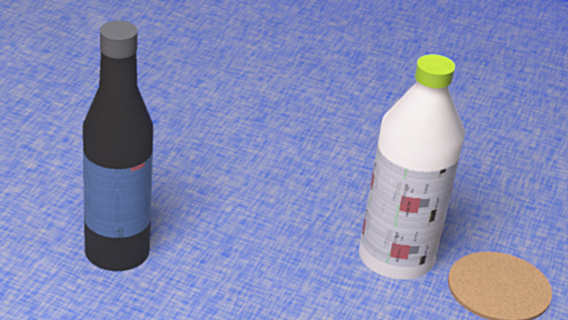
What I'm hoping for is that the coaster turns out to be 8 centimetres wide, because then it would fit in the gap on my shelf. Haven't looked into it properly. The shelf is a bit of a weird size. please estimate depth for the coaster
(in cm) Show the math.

Actual span: about 8.8 cm
Endpoints: (449, 272), (550, 301)
Span in pixels = sqrt((550 - 449)^2 + (301 - 272)^2) = 105 px
Focal length: about 1210 px
Distance = focal length * actual span / span in pixels = 1210 * 8.8 / 105 = 101.4 cm
